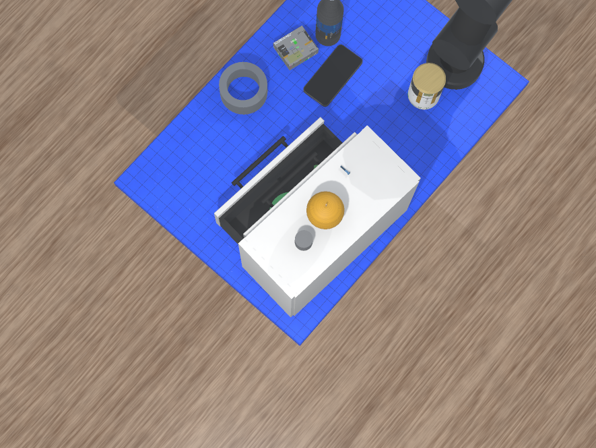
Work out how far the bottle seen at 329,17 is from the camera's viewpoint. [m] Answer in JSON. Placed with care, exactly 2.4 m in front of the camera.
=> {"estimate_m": 2.4}
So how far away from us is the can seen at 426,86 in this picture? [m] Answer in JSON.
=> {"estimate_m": 2.41}
